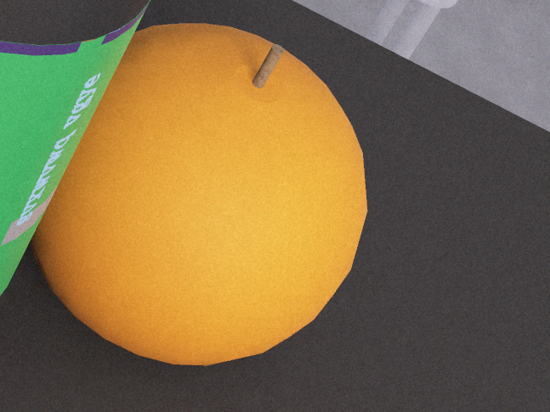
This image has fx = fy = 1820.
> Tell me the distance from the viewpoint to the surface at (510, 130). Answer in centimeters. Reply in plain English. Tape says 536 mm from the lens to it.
53.6 centimetres.
